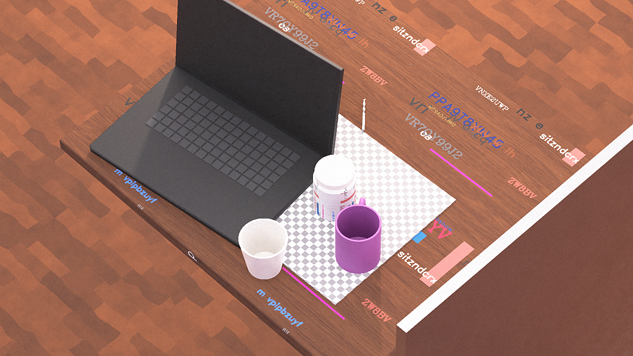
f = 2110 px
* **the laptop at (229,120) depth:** 12.2 ft.
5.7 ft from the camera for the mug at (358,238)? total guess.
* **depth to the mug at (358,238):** 11.7 ft.
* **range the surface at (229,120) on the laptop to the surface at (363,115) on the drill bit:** 0.8 ft.
